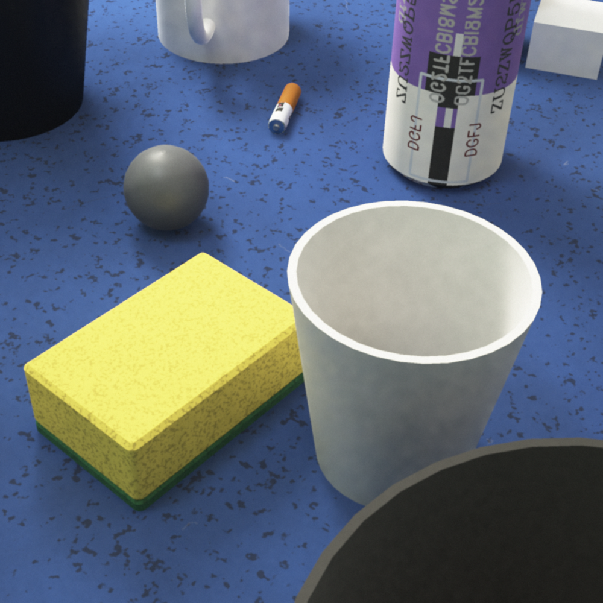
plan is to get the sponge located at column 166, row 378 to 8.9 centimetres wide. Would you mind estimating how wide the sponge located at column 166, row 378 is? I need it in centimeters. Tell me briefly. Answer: 7.2 centimetres
